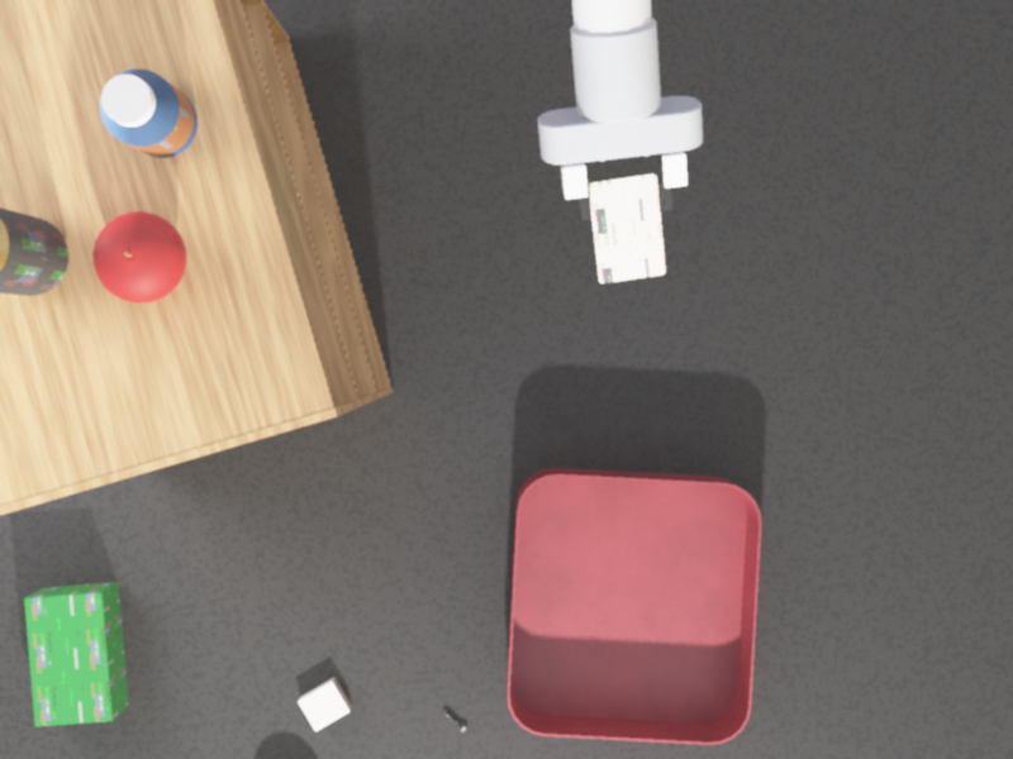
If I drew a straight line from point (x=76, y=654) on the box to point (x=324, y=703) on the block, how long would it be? 0.25 meters
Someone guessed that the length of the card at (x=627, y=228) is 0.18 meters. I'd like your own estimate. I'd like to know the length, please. 0.08 meters
